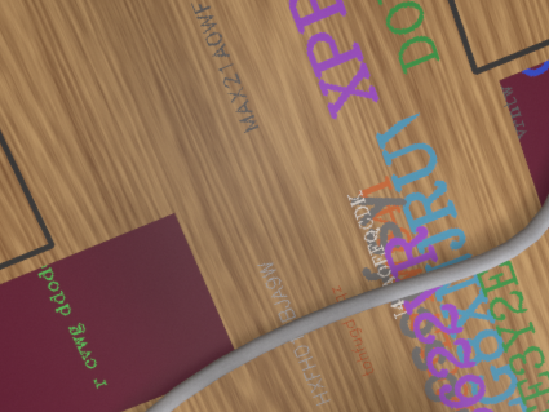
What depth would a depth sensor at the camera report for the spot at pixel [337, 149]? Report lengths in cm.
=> 19.4
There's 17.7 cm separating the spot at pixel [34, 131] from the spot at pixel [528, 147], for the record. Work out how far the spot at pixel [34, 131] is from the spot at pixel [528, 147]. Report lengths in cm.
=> 17.7
